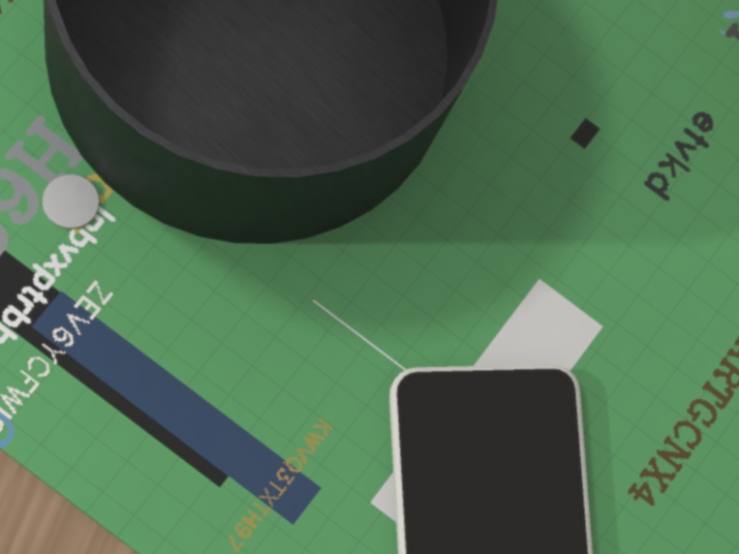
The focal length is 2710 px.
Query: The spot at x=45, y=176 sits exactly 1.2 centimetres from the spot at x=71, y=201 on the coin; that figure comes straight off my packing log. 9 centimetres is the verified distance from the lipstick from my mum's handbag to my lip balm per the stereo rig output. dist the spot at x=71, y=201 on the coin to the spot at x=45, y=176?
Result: 1.2 centimetres
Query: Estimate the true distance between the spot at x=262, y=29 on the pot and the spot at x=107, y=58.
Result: about 5.1 centimetres
